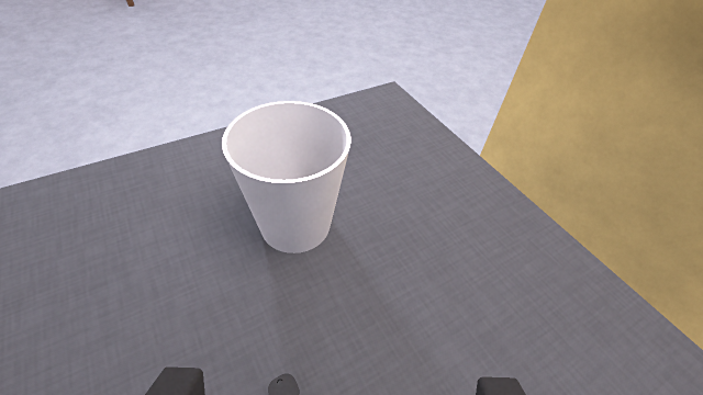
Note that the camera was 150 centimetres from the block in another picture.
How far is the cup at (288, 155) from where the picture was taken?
31.7 centimetres
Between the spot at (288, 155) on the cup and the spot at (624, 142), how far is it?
51.7 centimetres
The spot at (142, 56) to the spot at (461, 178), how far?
185.9 centimetres
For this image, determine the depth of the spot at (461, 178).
38.7 centimetres
